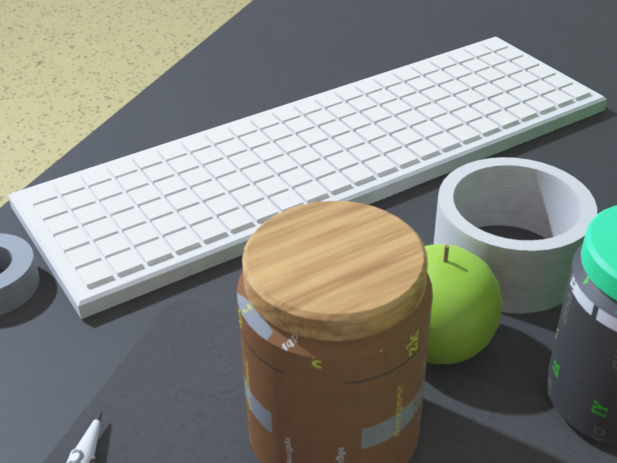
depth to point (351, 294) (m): 0.358
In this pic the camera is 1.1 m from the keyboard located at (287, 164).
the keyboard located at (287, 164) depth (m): 1.1
